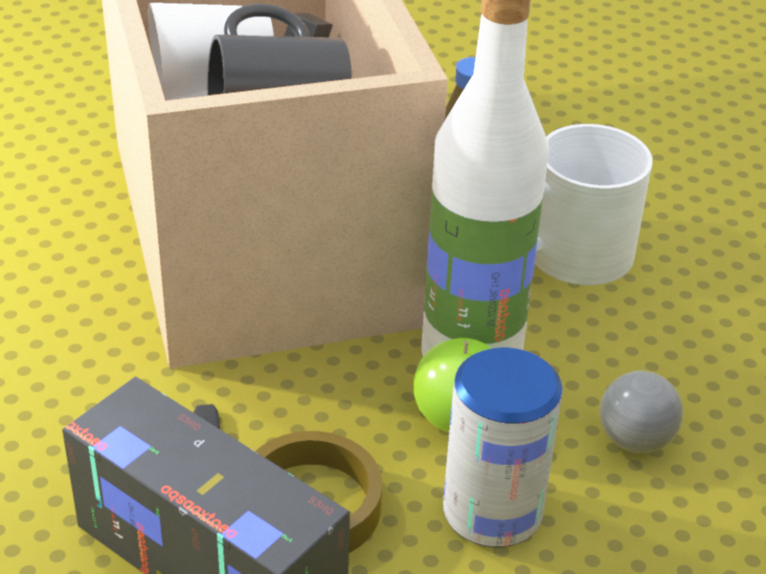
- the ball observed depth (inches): 36.9
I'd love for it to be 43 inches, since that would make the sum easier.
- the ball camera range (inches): 36.9
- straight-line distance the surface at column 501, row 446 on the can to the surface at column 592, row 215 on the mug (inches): 11.4
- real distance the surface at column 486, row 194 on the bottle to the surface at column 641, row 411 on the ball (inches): 7.1
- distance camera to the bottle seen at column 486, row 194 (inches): 35.9
